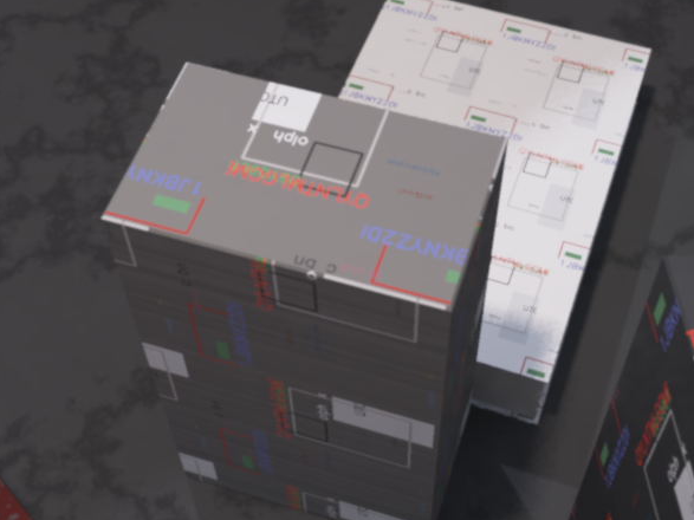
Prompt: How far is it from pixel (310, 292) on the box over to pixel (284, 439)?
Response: 9.9 cm

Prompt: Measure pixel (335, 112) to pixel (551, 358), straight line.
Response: 15.4 cm

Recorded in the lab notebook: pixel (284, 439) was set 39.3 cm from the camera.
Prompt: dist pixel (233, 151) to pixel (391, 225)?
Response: 5 cm

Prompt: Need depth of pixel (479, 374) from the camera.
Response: 44.9 cm

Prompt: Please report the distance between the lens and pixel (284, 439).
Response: 39.3 cm

